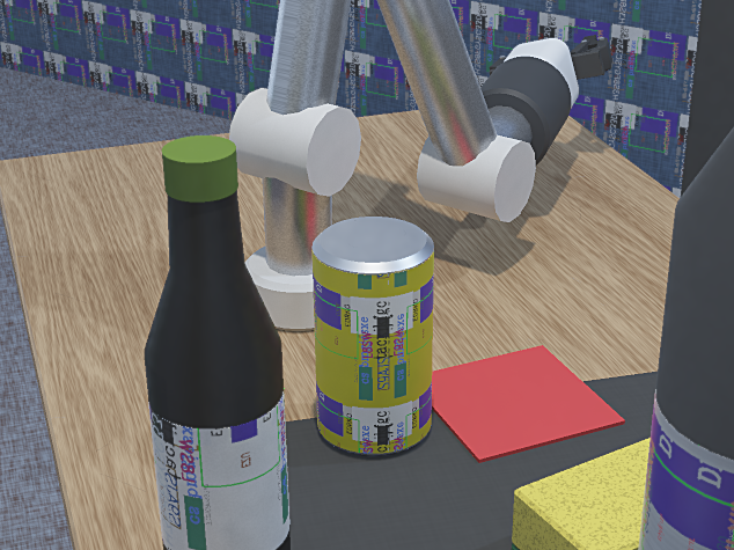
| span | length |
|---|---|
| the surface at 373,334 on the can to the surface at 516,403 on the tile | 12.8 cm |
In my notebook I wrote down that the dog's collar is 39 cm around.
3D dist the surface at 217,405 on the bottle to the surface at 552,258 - 46 cm
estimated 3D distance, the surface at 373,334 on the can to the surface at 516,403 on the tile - 12.8 cm
